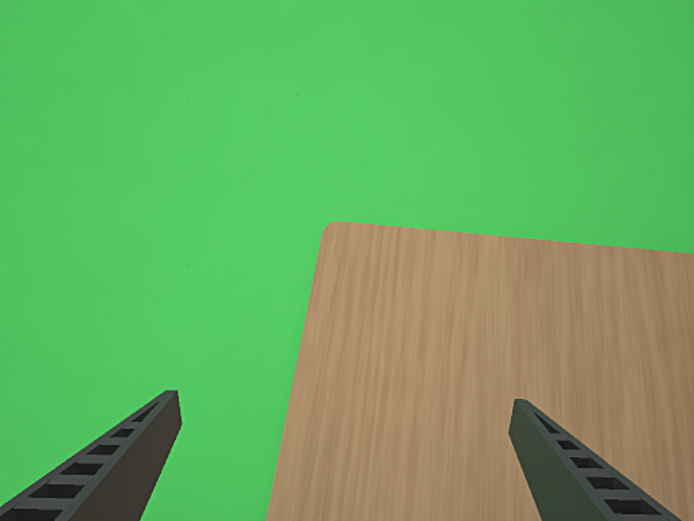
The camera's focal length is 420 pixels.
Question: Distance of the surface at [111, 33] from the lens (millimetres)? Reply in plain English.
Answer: 362 millimetres from the camera.

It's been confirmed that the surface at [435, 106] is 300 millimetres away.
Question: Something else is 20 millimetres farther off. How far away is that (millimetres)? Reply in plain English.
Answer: Going by the figure you gave, it's 320 millimetres.

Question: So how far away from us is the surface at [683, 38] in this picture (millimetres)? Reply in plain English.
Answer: 300 millimetres.

